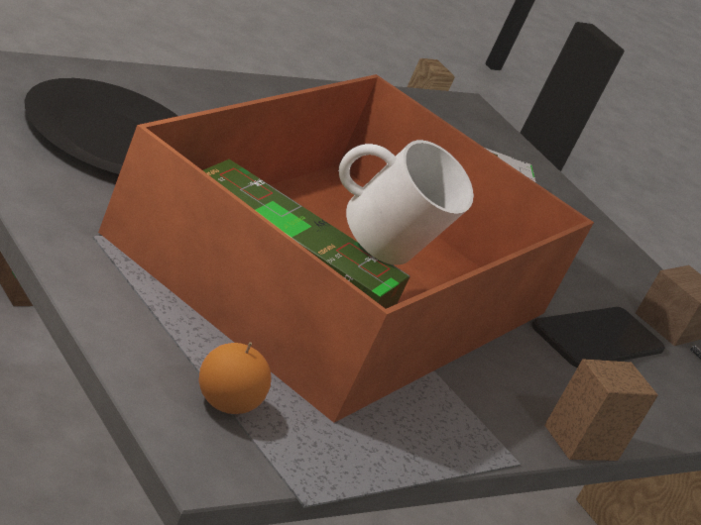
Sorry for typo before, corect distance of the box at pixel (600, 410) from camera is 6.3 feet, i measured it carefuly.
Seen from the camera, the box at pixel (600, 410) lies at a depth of 6.3 feet.
